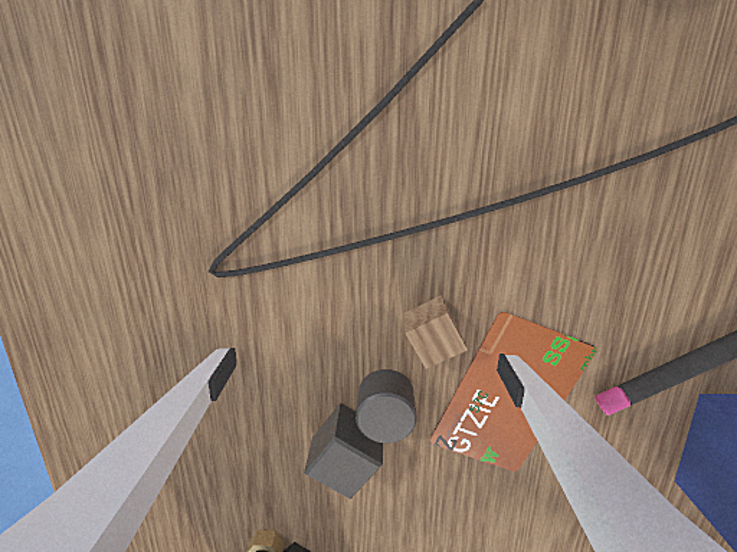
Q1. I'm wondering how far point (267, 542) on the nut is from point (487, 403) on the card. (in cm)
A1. 15.8 cm

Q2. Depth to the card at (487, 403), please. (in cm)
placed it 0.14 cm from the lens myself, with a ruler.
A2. I think there's been a mix-up: it looks like 20.6 cm, not 0.14 cm.

